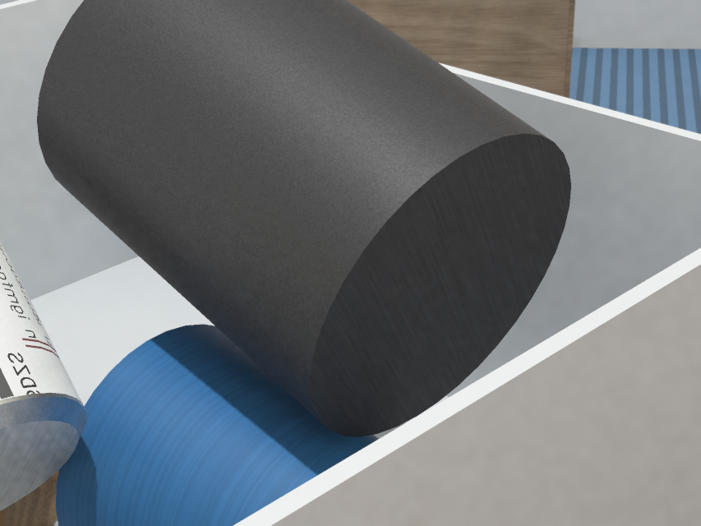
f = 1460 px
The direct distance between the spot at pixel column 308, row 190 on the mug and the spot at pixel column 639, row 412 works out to 90mm.
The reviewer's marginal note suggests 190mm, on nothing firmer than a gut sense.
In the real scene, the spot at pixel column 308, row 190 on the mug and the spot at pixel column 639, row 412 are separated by 90mm, point to point.
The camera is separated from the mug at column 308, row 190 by 323mm.
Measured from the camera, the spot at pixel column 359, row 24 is 358mm away.
